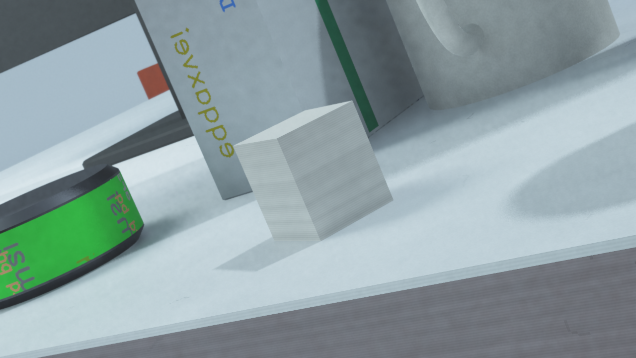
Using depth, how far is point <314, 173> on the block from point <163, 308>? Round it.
around 6 centimeters
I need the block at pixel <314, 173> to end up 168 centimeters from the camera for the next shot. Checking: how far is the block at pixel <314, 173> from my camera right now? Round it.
around 35 centimeters
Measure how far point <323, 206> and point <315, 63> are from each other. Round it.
around 14 centimeters
